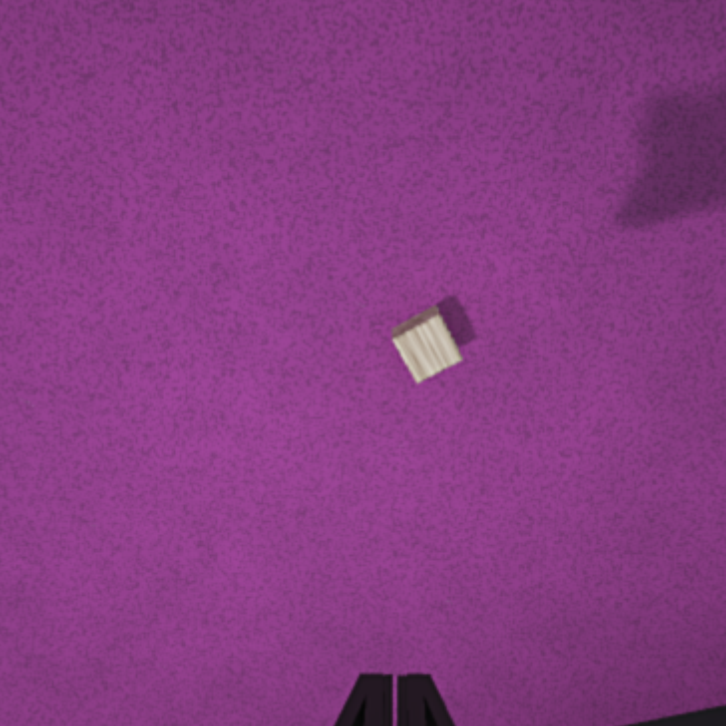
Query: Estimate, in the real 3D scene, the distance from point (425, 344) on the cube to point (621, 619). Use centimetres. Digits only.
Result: 24.2
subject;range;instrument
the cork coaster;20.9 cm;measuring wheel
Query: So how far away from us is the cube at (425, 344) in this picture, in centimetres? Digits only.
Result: 33.5
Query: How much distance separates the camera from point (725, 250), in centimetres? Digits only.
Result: 34.4
